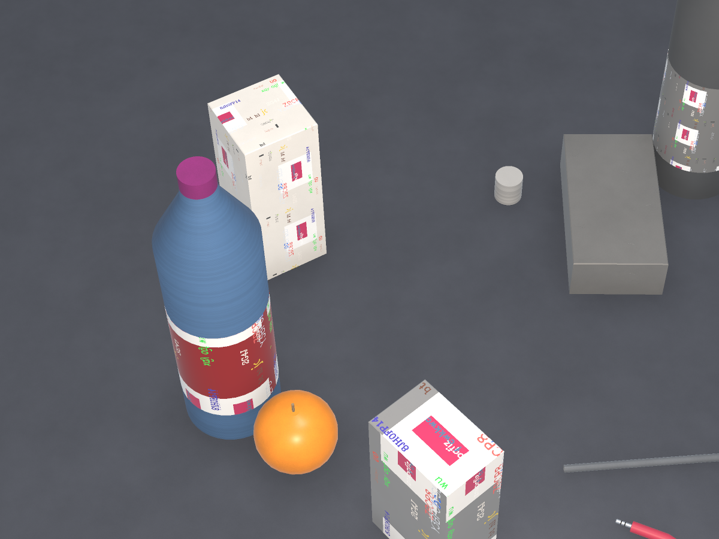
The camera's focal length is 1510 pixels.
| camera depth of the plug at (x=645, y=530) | 128.1cm |
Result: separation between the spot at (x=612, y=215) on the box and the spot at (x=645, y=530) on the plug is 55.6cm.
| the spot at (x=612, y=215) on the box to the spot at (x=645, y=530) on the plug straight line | 55.6cm |
